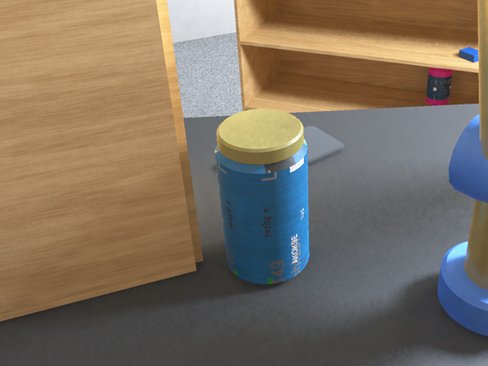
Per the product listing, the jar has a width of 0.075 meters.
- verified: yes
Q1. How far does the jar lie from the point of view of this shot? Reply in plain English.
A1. Depth: 0.469 meters.

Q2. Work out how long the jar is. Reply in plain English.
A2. 0.156 meters end to end.

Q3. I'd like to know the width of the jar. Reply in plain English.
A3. You said it's 0.075 meters.

